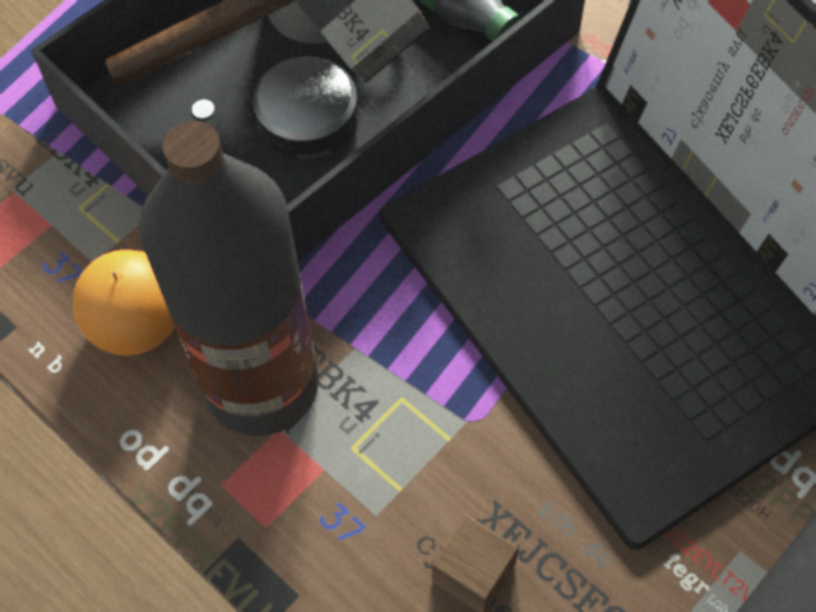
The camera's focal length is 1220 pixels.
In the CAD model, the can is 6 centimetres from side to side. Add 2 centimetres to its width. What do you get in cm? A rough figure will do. 8 centimetres.
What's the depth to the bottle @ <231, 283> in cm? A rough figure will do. Roughly 50 centimetres.
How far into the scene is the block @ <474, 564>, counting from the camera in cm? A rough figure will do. Roughly 59 centimetres.
